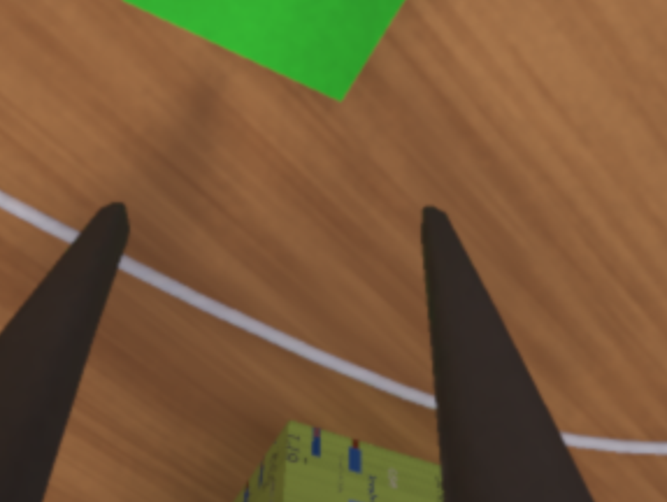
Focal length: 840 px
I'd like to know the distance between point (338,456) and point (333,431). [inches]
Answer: Point (338,456) and point (333,431) are 0.4 inches apart.
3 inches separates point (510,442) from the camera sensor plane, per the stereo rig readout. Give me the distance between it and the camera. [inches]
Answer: The camera is separated from point (510,442) by 3 inches.
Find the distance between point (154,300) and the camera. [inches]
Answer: The distance from the camera to point (154,300) is 10.5 inches.
